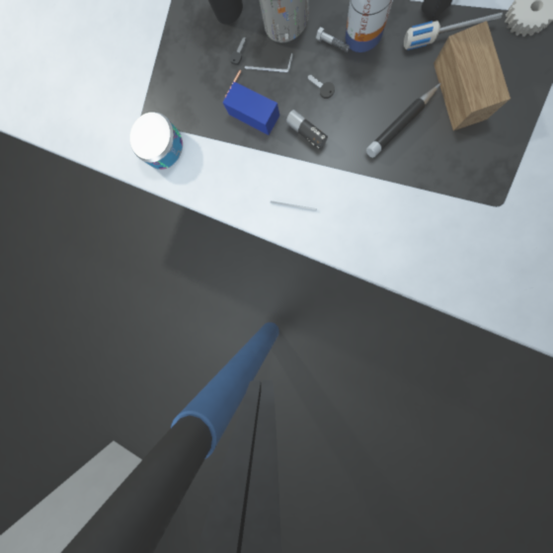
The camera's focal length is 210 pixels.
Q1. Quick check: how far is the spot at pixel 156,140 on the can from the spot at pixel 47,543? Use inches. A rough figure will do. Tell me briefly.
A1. Just about 59 inches.

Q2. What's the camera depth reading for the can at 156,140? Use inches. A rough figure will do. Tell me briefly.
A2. 14 inches or so.

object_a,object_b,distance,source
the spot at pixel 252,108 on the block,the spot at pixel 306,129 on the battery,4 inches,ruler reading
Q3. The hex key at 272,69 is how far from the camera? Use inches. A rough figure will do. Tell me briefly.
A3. That's 15 inches.

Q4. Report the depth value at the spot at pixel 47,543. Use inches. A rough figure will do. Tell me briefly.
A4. 33 inches from the camera.

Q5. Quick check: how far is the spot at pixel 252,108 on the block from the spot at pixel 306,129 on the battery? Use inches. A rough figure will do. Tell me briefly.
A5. It's 4 inches.

